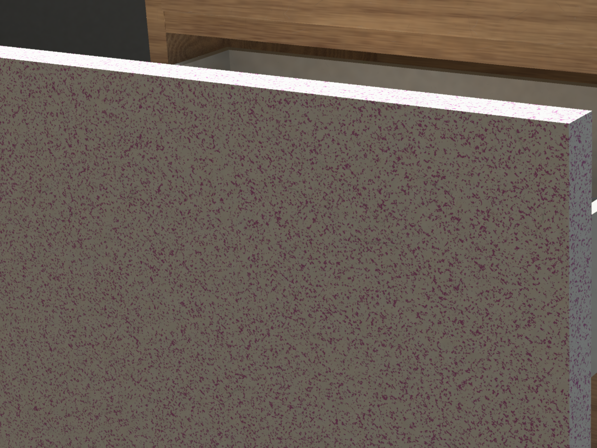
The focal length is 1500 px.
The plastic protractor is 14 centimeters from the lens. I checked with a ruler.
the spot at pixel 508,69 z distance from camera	128 centimeters
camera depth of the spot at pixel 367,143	62.2 centimeters
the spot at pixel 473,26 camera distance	94.8 centimeters
